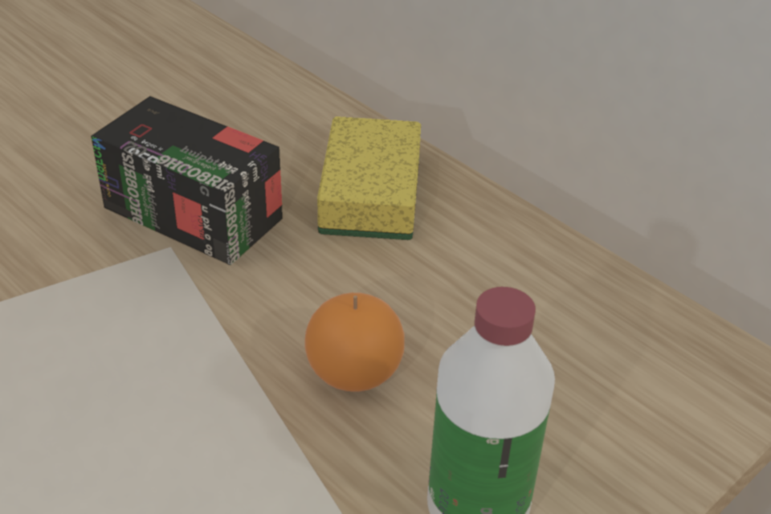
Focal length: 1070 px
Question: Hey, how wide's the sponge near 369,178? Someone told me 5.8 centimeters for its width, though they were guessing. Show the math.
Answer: Distance from the camera ~ 82.5 cm
Endpoints: (322, 174), (416, 181)
Size in the image = sqrt((416 - 322)**2 + (181 - 174)**2) = 94 px
Real size = distance from the camera * size in the image / focal length = 82.5 * 94 / 1070 = 7.2 cm
